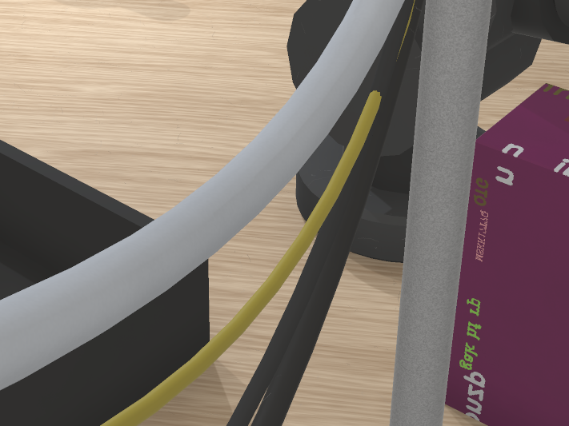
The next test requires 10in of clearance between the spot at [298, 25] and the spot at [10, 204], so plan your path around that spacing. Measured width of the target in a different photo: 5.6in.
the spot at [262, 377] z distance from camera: 12.8in.
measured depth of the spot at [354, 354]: 29.1in.
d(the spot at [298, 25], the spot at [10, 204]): 8.2in.
